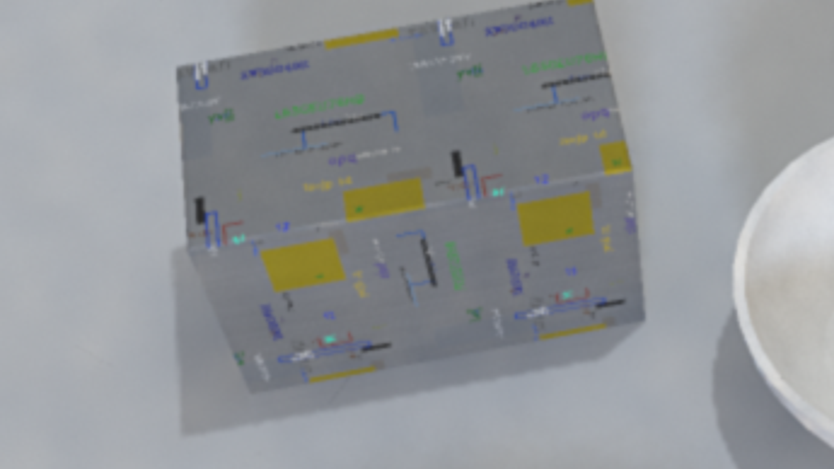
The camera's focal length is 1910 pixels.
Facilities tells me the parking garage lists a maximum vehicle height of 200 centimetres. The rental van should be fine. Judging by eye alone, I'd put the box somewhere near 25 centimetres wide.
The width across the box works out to 12 centimetres.
